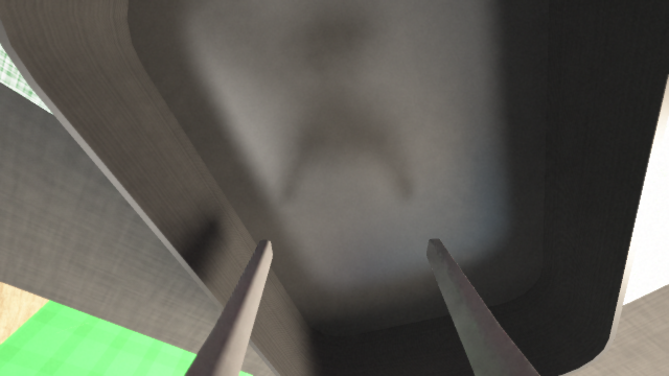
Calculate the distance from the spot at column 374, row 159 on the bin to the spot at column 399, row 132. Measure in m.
0.019
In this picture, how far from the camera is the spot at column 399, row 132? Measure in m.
0.134
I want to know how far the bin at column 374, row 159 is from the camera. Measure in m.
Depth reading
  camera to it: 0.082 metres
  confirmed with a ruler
0.082
